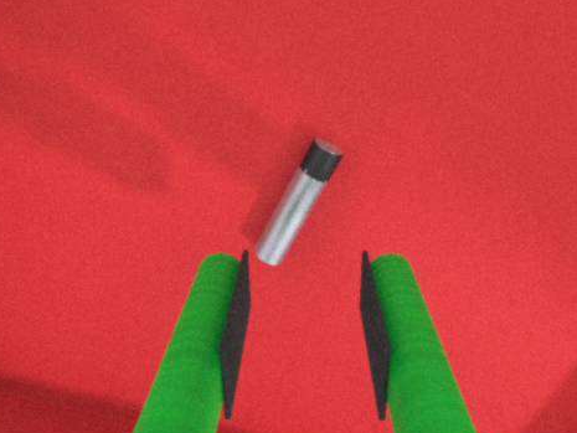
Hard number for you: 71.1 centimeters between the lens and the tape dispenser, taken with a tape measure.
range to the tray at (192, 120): 14.9 centimeters
